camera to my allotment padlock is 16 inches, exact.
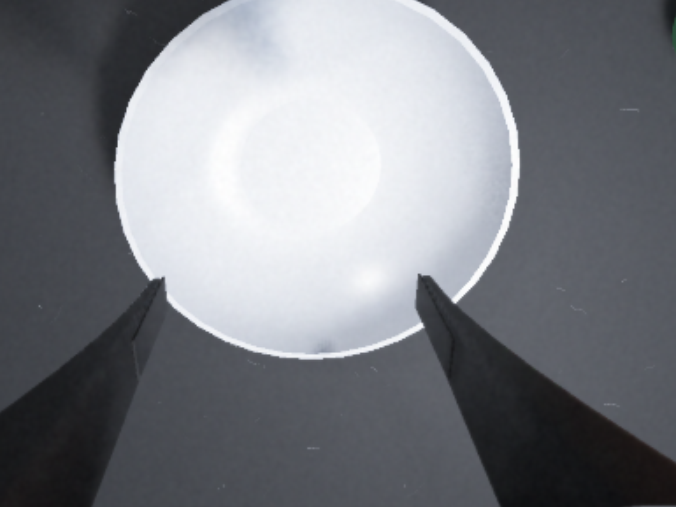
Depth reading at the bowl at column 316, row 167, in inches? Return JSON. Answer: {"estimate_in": 10.3}
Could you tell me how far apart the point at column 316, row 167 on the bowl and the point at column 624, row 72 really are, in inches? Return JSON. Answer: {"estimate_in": 6}
